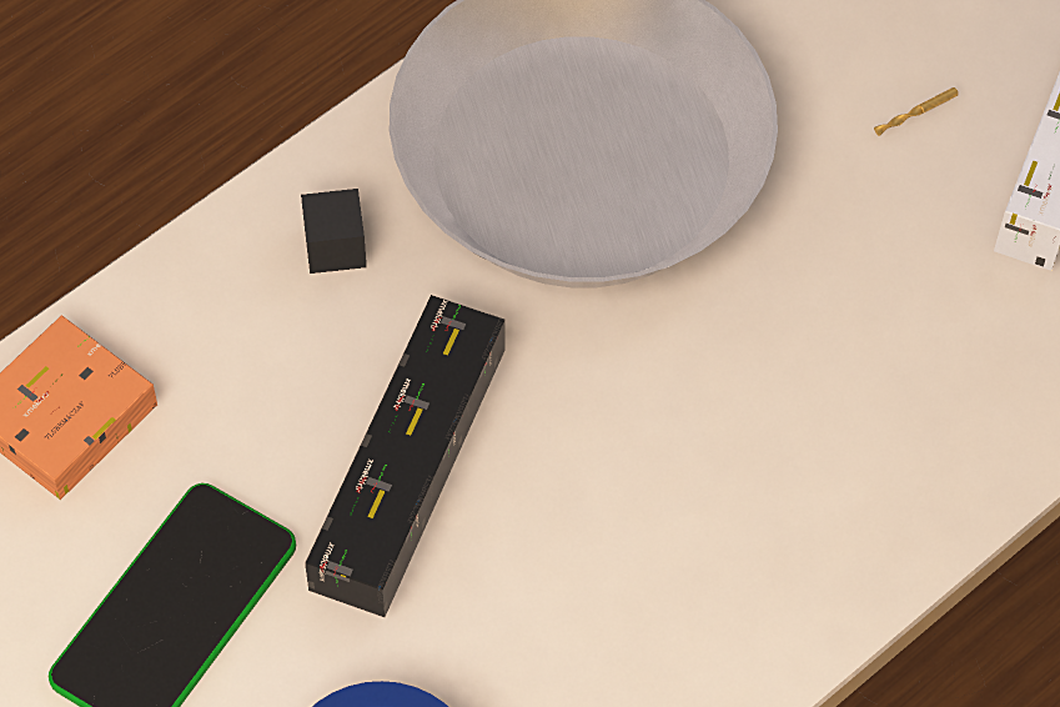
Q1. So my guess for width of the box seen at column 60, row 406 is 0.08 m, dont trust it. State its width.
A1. roughly 0.09 m

